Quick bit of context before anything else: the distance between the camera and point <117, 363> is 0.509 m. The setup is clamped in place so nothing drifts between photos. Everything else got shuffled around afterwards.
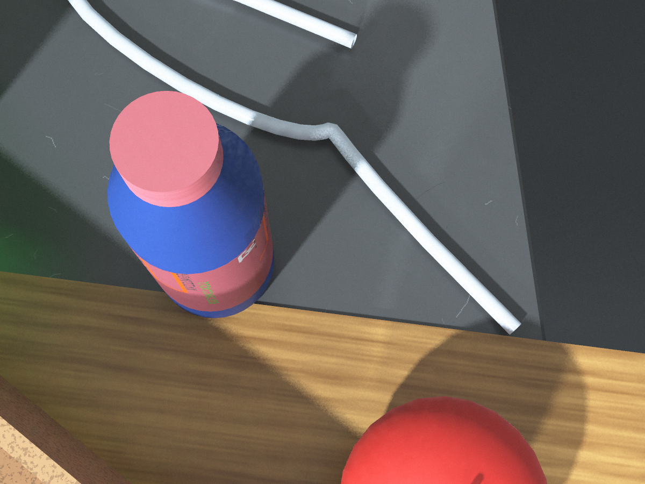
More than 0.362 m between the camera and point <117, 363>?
Yes.
